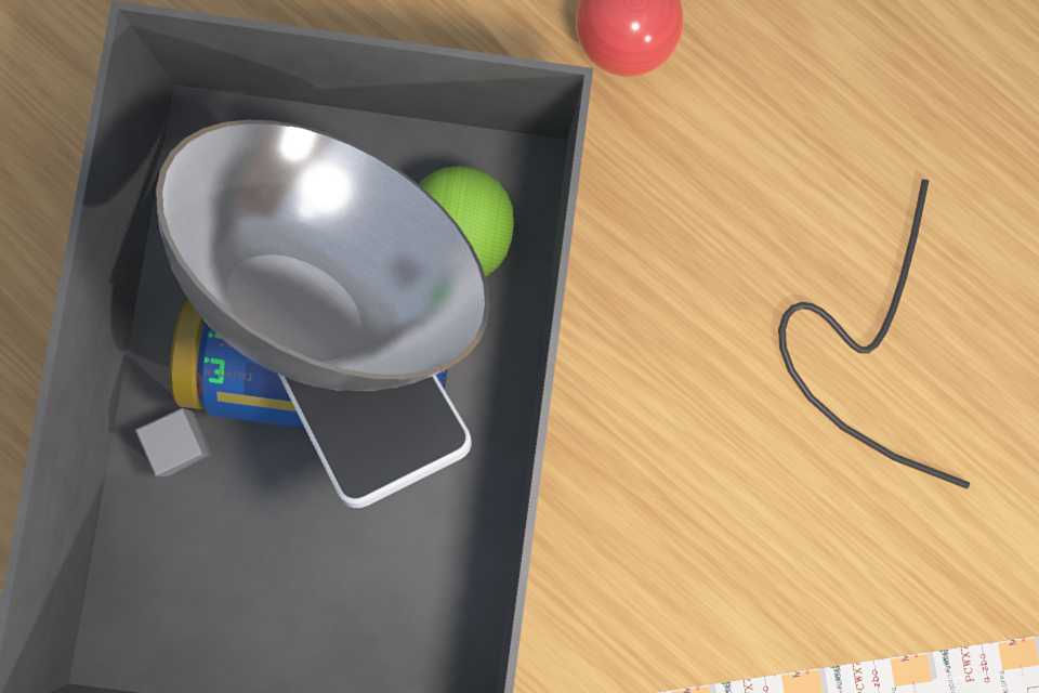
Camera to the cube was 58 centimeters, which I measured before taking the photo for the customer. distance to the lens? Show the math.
Distance ~ 58.0 cm (from the question)
There's nothing to calculate: the depth is 58.0 cm.
